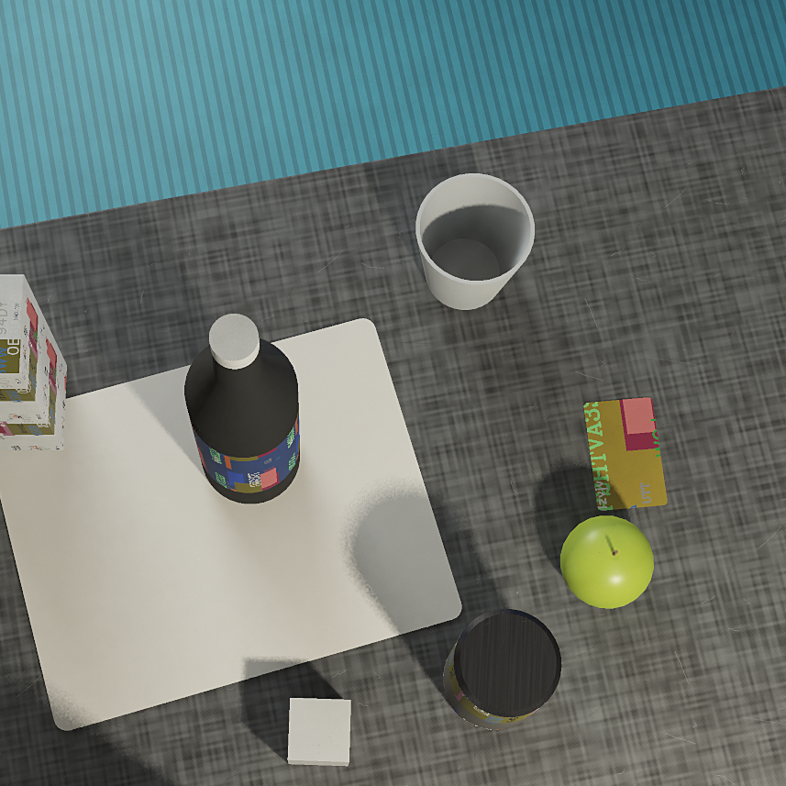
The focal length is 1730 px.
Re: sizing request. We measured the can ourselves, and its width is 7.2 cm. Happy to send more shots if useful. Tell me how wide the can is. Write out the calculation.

Real size = 7.2 cm (given)
So the width is 7.2 cm.
